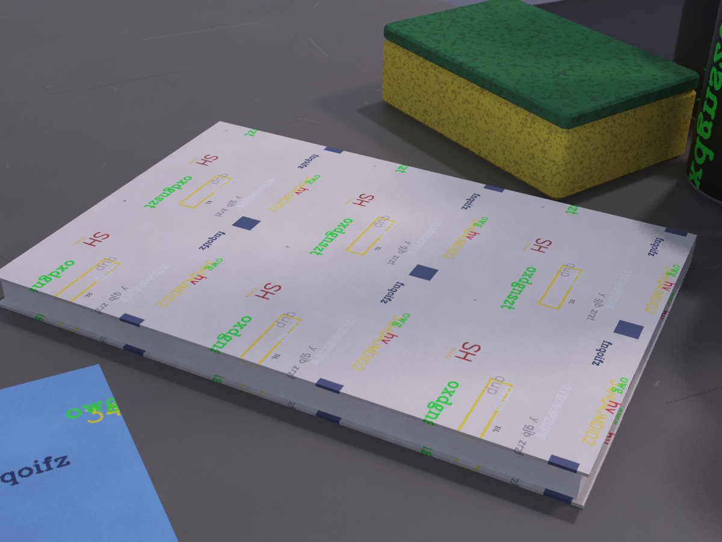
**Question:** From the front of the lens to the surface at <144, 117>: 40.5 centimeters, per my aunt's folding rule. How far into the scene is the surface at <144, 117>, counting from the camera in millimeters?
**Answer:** 405 mm.

